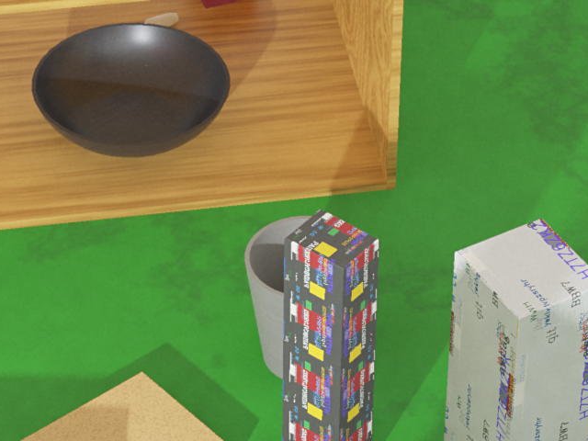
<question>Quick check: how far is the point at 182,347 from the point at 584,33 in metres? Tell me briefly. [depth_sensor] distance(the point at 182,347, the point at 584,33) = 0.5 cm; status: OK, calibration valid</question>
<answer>It looks closer to 0.5m, so I'd double-check that 0.5 cm.</answer>
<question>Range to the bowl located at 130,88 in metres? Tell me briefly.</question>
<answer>Around 2.3m.</answer>
